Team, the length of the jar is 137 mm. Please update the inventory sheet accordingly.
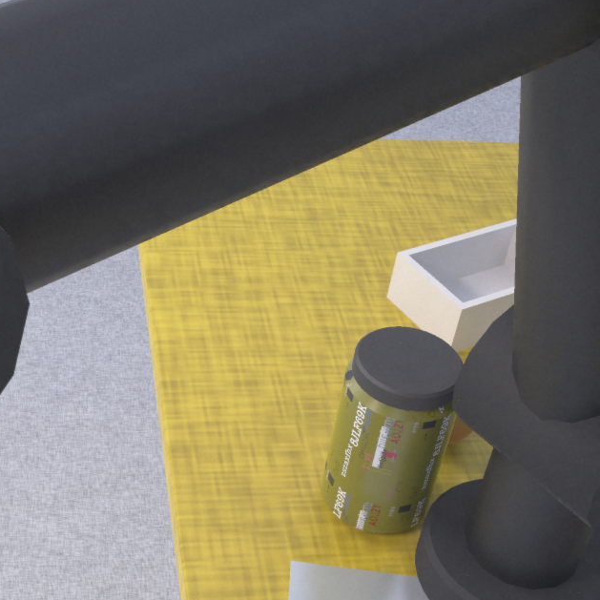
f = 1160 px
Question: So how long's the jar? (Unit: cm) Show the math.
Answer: Physical span ≈ 13.7 cm (given)
No estimate is needed, so the answer is 13.7 cm.
